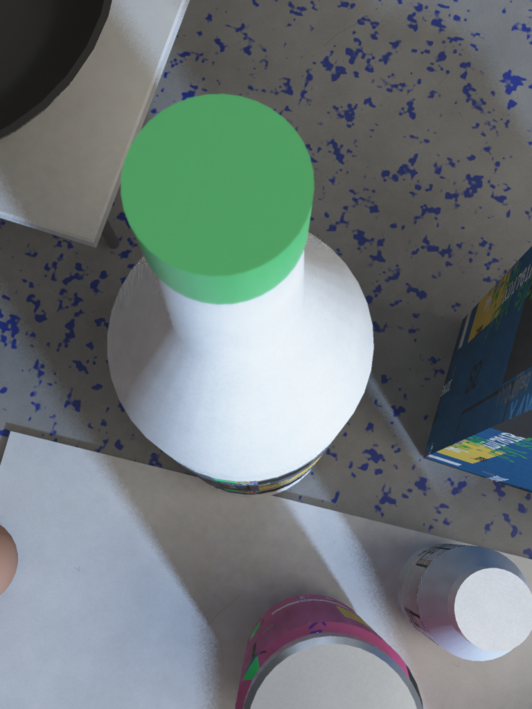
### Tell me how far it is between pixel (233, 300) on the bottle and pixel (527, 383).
Just about 149 mm.

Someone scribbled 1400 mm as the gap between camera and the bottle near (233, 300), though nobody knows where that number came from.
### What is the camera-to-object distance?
Its depth is about 146 mm.

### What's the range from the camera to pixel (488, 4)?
Estimated at 477 mm.

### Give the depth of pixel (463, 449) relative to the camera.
I'd estimate 361 mm.

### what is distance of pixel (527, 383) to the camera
Estimated at 266 mm.

